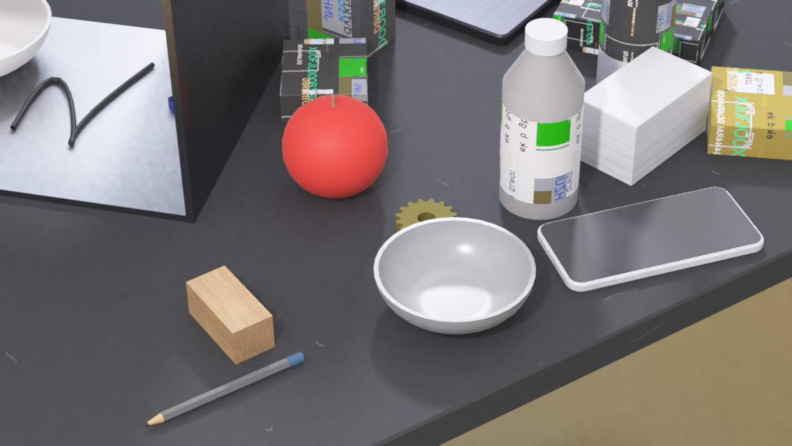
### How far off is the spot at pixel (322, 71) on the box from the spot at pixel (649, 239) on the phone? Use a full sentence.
Measured in 3D, the distance from the spot at pixel (649, 239) on the phone to the spot at pixel (322, 71) on the box is 316 millimetres.

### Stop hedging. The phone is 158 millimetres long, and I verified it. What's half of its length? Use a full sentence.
Going by the figure you gave, it's 79 millimetres.

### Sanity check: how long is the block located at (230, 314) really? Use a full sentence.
The overall length of the block located at (230, 314) works out to 73 millimetres.

